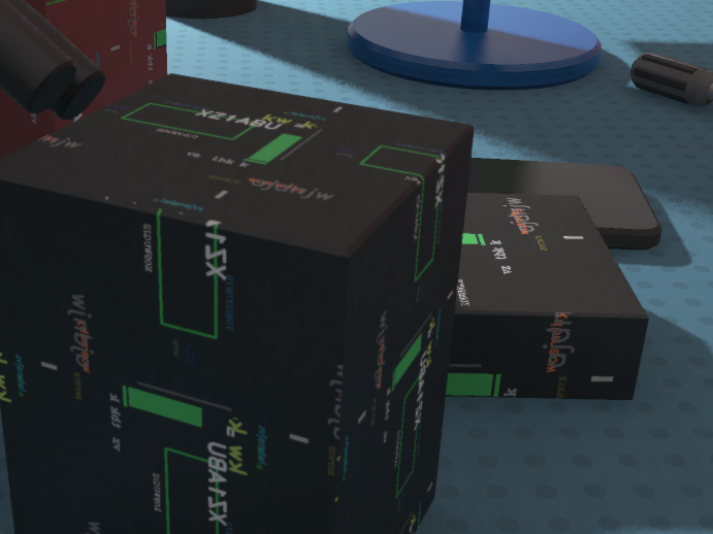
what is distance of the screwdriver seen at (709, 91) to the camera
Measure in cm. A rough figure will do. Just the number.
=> 56
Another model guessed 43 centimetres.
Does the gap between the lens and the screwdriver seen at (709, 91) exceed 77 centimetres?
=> no
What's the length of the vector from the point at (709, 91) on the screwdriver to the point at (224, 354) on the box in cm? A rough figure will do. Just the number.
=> 43
